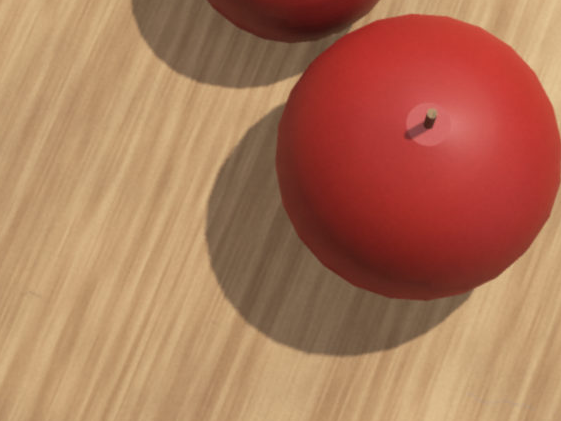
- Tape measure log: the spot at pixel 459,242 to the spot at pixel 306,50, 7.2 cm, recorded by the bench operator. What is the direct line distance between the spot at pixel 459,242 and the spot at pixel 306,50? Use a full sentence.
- The Euclidean distance from the spot at pixel 459,242 to the spot at pixel 306,50 measures 7.2 cm.
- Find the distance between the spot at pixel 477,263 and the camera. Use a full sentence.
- The spot at pixel 477,263 is at a depth of 27.8 cm.
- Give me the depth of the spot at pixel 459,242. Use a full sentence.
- The z-distance from the camera to the spot at pixel 459,242 is 27.3 cm.
